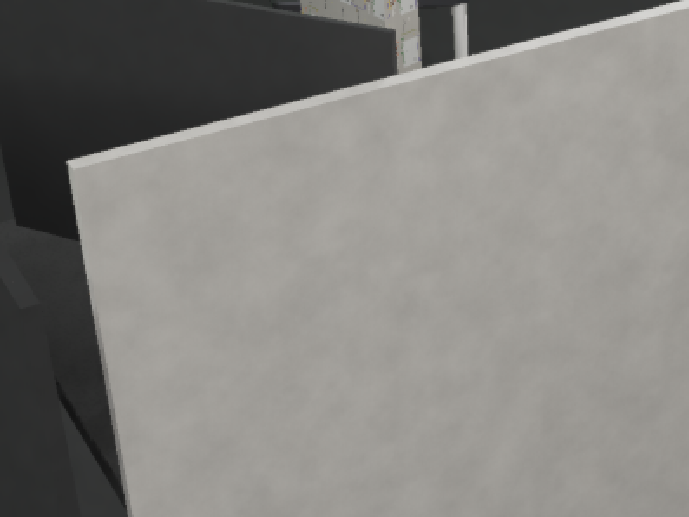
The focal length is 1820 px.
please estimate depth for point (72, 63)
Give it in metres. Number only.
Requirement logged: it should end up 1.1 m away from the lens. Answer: 2.09
